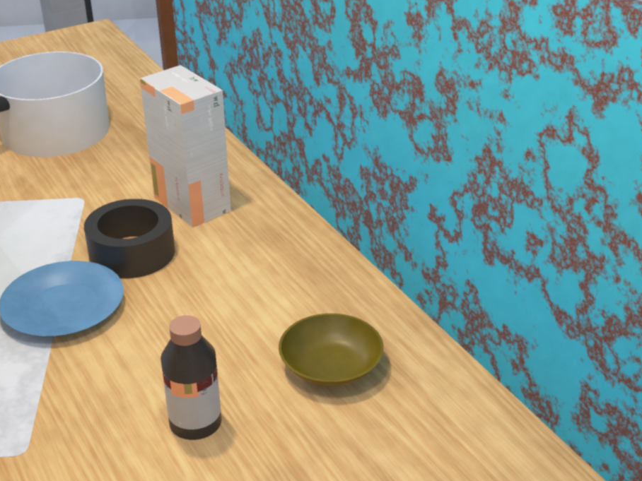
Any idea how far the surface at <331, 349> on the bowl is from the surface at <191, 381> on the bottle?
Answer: ~8 in
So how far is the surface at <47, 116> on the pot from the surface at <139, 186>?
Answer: ~7 in
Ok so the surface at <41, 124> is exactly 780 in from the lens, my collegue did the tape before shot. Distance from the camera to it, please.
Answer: I think there's been a mix-up: it looks like 56.9 in, not 780 in.
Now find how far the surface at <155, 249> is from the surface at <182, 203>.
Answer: ~4.5 in
